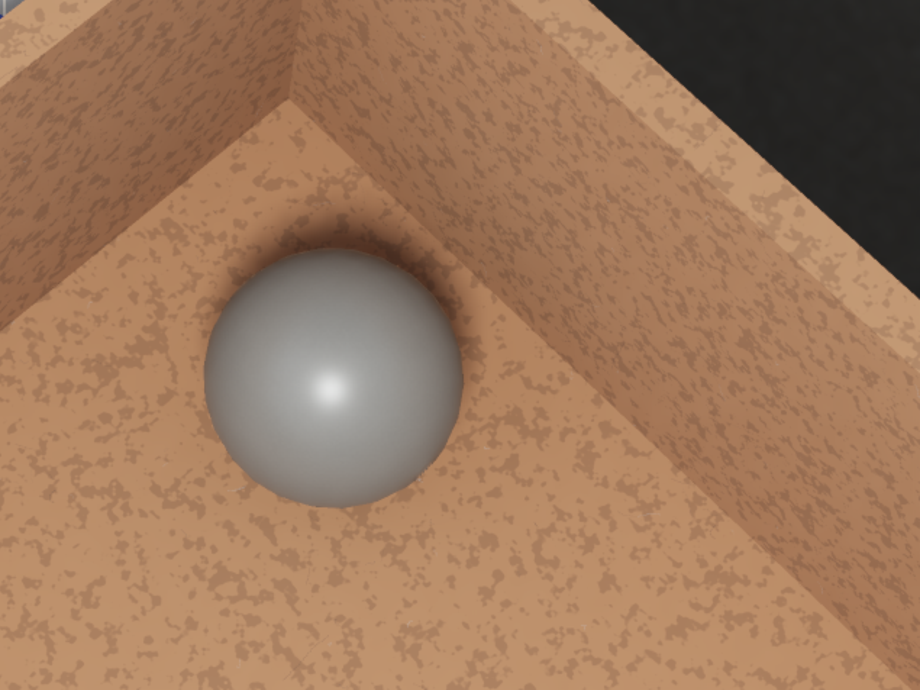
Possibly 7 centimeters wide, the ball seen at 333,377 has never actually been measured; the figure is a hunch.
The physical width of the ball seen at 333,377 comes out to 6 centimeters.
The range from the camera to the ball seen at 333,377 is 87 centimeters.
